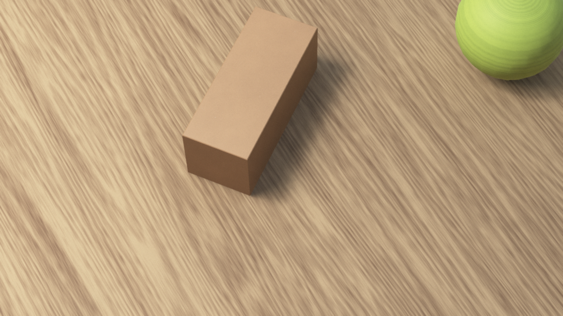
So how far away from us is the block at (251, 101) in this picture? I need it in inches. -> 31
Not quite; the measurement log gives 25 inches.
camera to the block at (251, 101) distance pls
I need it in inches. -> 25
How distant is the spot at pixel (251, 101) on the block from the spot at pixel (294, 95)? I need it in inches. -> 1.4
